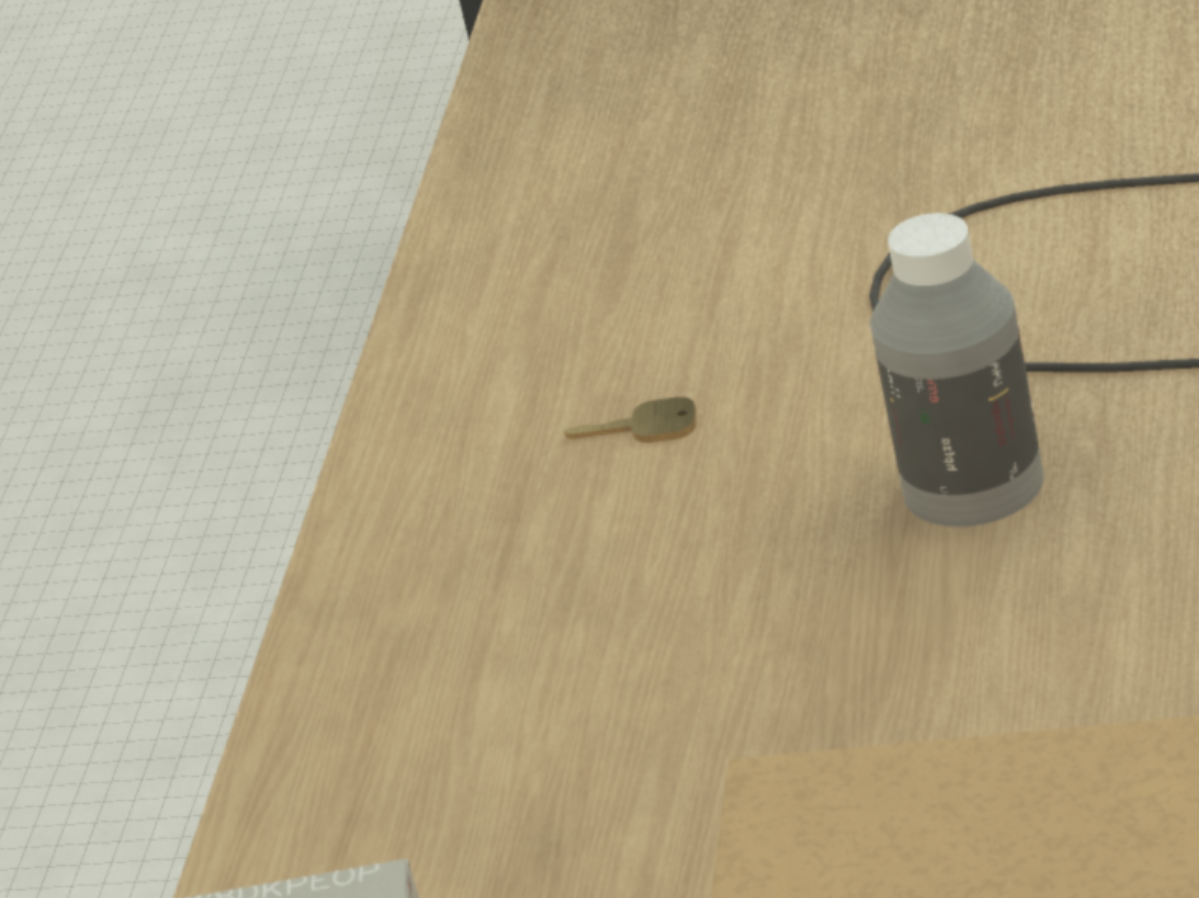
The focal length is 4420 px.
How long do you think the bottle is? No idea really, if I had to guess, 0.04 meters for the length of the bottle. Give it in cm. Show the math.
Depth ≈ 166.7 cm
Opposite edges: (924, 214), (980, 524)
Span in pixels = √((980 - 924)² + (524 - 214)²) = 315 px
Actual span = depth · span in pixels / focal length = 166.7 · 315 / 4420 = 11.9 cm
